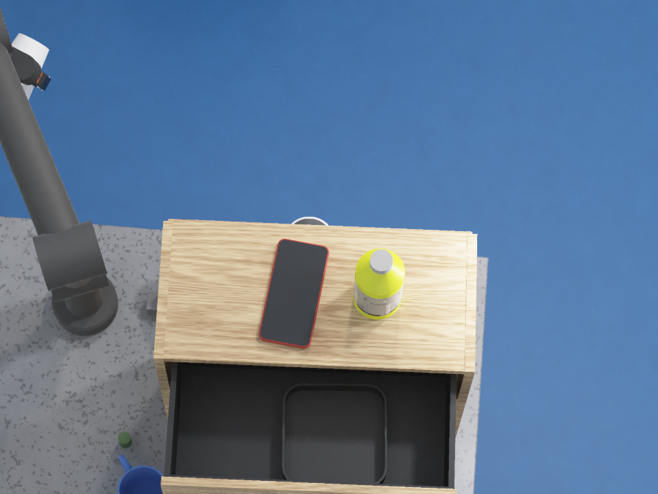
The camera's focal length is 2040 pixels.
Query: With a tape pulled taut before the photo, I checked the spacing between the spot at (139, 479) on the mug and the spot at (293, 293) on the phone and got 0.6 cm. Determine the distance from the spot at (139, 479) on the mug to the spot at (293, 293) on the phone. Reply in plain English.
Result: I think there's been a mix-up: it looks like 0.6 m, not 0.6 cm.
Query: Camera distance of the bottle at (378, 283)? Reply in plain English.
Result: Looks like 2.7 m.
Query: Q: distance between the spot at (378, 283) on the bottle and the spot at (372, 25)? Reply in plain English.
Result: Looks like 2 m.
